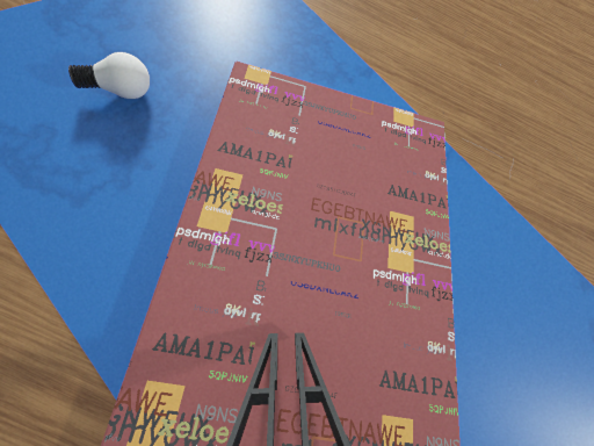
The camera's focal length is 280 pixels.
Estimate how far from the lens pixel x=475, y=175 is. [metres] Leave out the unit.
0.206
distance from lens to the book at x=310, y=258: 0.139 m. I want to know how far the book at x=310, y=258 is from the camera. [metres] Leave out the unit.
0.139
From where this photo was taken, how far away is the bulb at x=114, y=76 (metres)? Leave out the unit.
0.142
